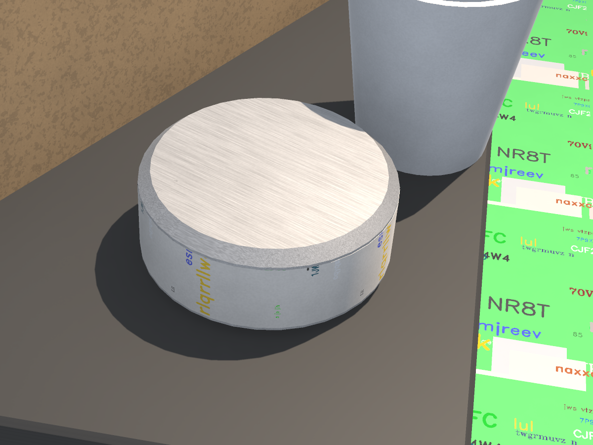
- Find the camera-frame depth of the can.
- ~364 mm
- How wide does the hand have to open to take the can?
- ~82 mm
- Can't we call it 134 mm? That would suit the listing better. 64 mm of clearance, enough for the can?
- No
